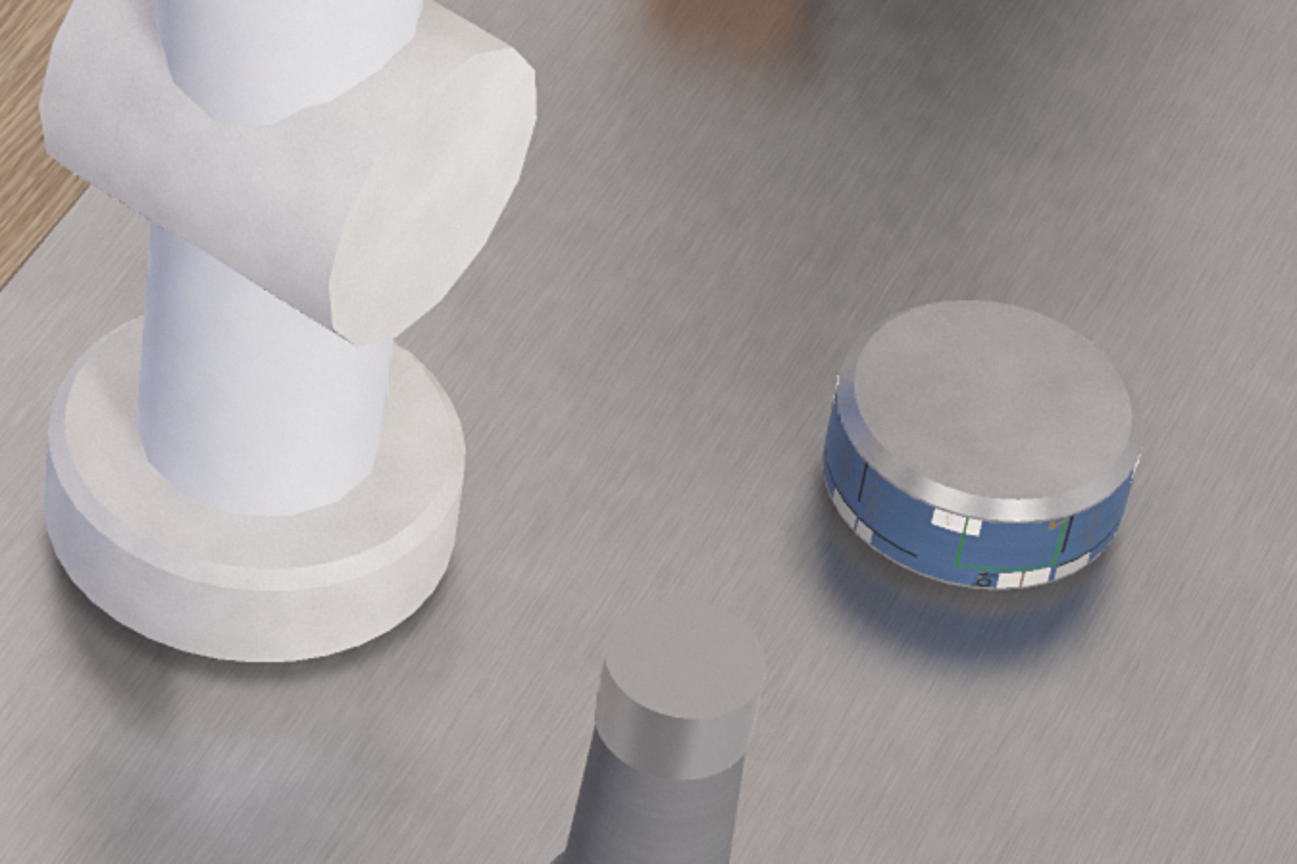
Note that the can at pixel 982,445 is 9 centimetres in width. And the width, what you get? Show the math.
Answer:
Physical span = 9.0 cm (as stated)
Answer: 9.0 cm
